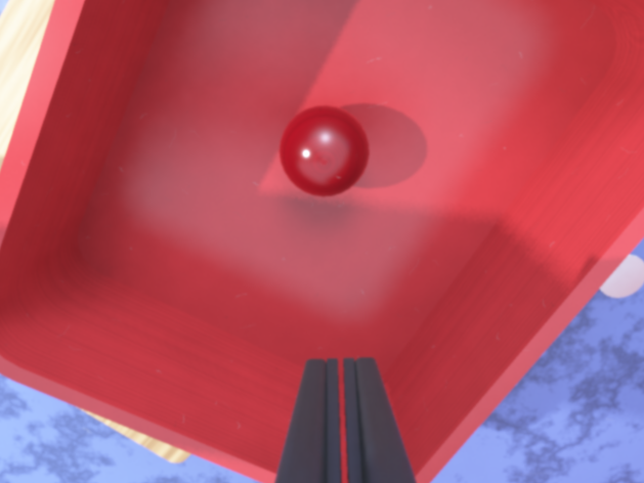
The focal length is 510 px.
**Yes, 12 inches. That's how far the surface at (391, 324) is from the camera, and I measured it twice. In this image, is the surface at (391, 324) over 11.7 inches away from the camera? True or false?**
True

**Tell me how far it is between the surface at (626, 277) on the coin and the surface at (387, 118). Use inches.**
6.6

